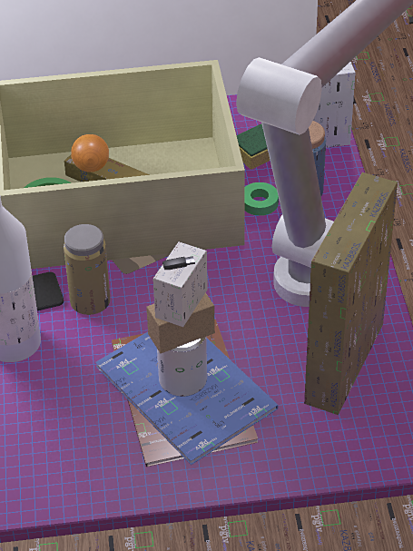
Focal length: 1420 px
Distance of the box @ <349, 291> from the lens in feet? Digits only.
6.5

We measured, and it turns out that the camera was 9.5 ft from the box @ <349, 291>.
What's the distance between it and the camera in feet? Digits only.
9.5

